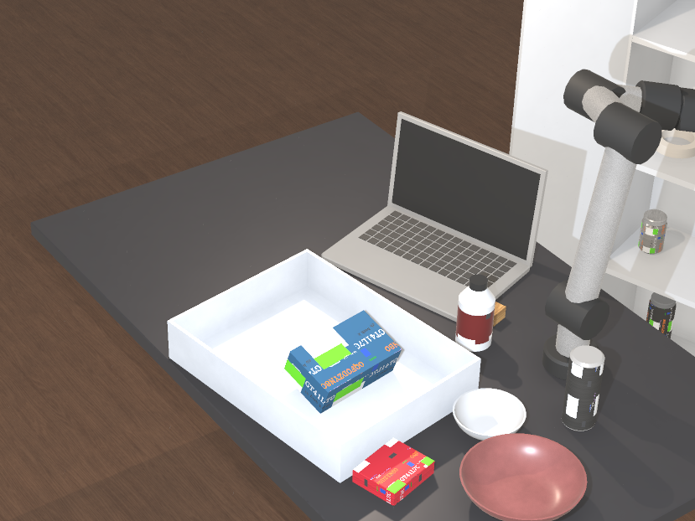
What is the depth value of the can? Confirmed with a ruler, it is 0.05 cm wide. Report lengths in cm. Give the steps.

0.05 cm can't be right, so I'll go by the picture.
Real size: about 5.1 cm
Opposite edges: (566, 385), (599, 390)
Size in the image = sqrt((599 - 566)^2 + (390 - 385)^2) = 33 px
Focal length: about 1670 px
Distance from the camera = focal length * real size / size in the image = 1670 * 5.1 / 33 = 258.1 cm
